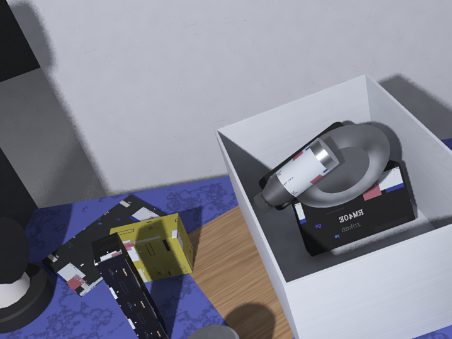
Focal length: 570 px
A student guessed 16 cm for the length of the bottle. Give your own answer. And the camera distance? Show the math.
Actual size ~ 13.0 cm
Edge pixels: (258, 207), (330, 149)
Size in pixels = sqrt((330 - 258)**2 + (207 - 149)**2) = 92 px
Distance = focal length * actual size / size in pixels = 570 * 13.0 / 92 = 80.5 cm
